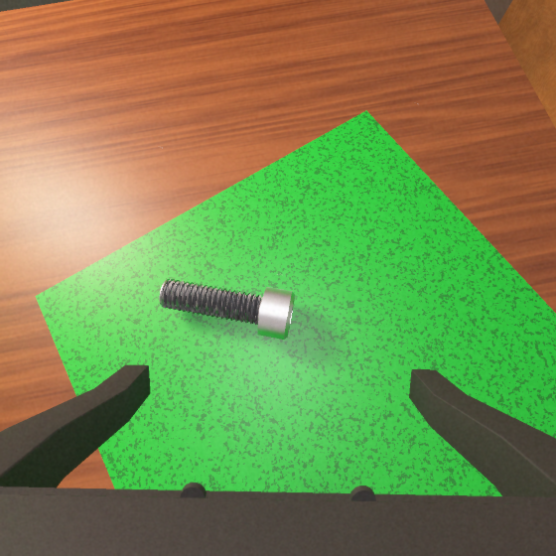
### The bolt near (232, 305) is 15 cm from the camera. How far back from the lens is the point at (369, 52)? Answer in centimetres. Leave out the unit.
21.8

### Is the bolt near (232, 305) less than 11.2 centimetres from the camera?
Nope.

